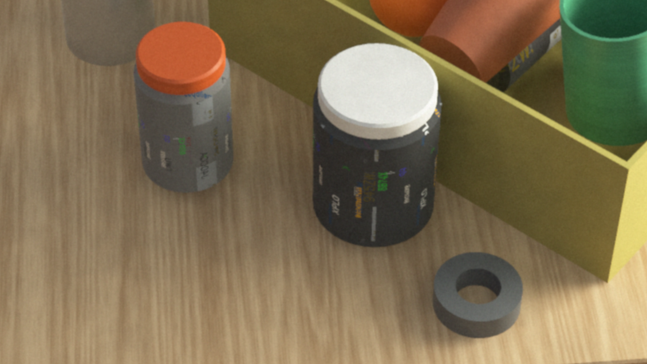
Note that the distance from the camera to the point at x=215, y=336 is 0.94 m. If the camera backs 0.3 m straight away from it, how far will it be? 1.24 m
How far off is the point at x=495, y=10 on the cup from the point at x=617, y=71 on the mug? 0.07 m
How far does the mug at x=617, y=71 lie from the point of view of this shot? 0.94 m
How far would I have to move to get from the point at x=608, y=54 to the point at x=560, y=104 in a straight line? 0.12 m
